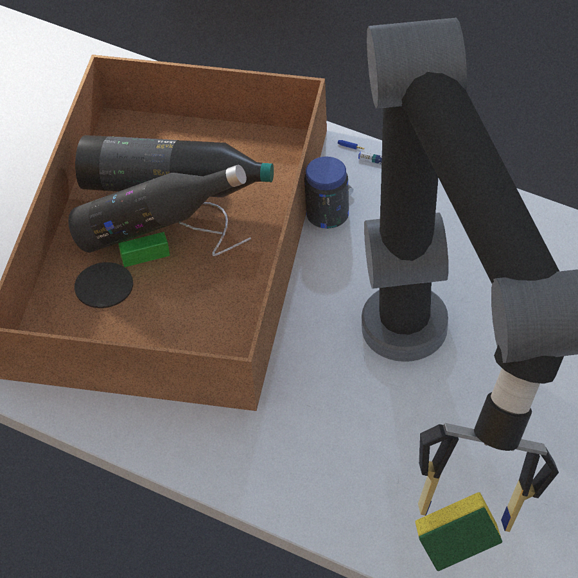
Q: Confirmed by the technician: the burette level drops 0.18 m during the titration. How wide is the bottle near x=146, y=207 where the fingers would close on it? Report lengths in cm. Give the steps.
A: Depth ~ 245.5 cm
Edges: (150, 180), (165, 226)
Size in pixels = sqrt((165 - 150)**2 + (226 - 180)**2) = 48 px
Focal length ~ 1590 px
True size = depth * size in pixels / focal length = 245.5 * 48 / 1590 = 7.4 cm
